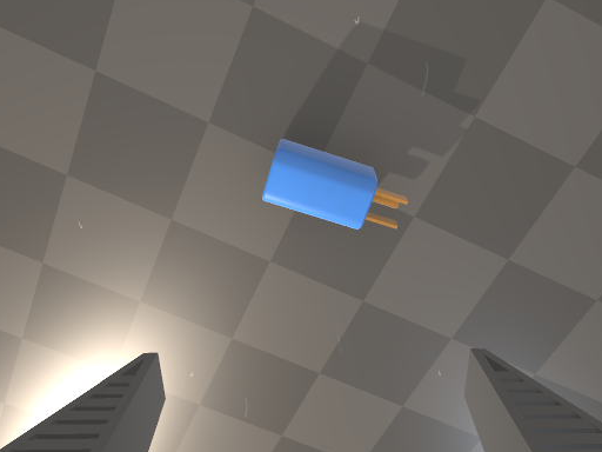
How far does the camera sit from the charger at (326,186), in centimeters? 20
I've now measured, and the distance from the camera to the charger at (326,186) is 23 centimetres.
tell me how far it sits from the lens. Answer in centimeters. 23
